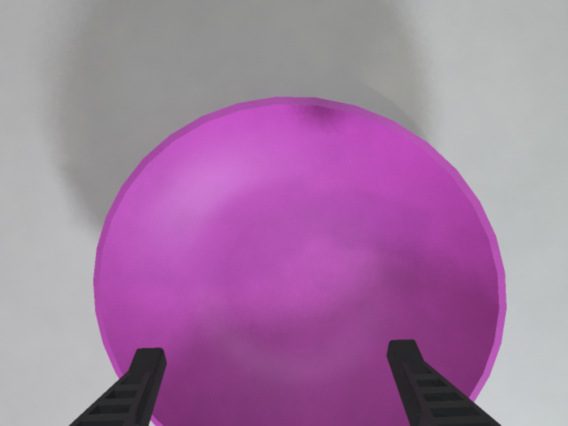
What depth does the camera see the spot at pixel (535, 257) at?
Approx. 7.2 inches.
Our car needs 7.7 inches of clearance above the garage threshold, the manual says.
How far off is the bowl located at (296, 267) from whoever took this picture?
Approx. 7.6 inches.
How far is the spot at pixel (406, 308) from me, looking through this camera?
Approx. 7.3 inches.
